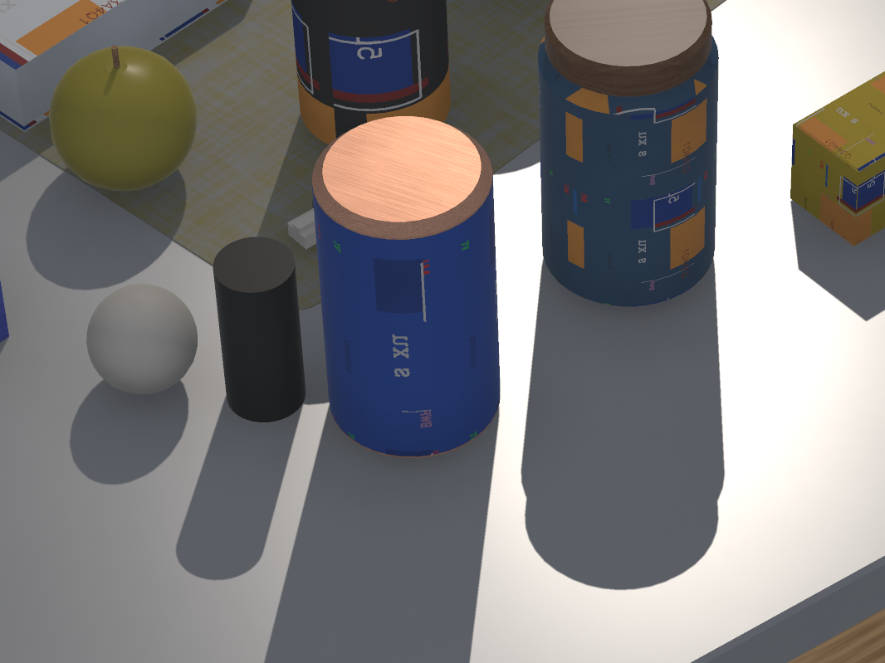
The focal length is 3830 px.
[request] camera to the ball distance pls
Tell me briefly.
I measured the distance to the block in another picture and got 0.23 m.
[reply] About 1.46 m from the camera.
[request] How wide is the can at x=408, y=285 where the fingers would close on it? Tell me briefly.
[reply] Looks like 0.06 m.
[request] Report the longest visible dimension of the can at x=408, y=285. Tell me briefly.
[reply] 0.13 m or so.
